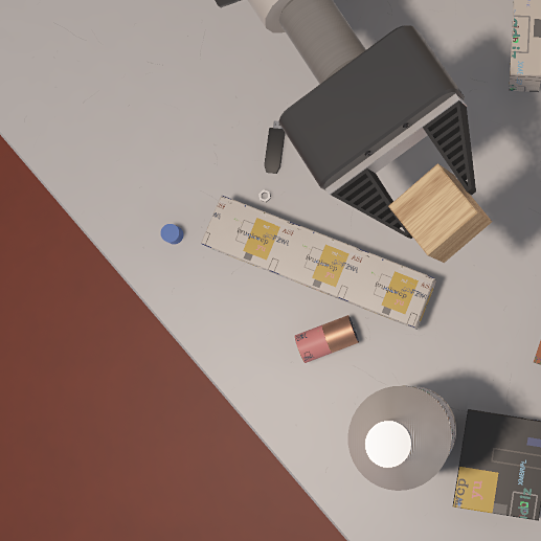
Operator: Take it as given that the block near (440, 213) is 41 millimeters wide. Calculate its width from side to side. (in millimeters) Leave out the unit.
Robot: 41
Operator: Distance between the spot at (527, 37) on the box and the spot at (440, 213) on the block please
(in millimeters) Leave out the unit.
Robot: 230
